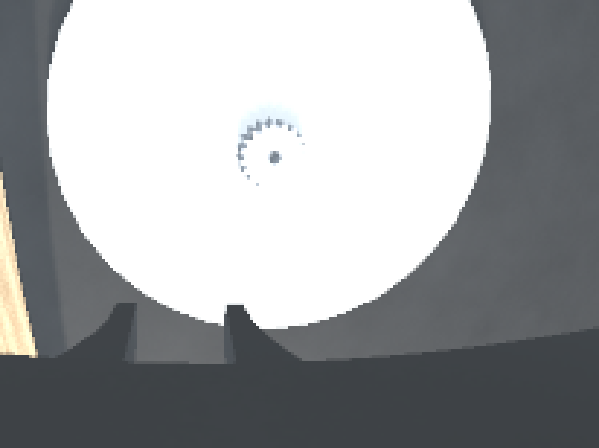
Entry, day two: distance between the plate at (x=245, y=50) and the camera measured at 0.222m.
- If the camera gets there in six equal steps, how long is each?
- 0.037m
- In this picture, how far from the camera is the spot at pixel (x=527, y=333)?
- 0.325m
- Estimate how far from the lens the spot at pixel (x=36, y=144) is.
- 0.216m
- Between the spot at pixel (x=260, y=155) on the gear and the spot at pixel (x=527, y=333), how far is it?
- 0.21m
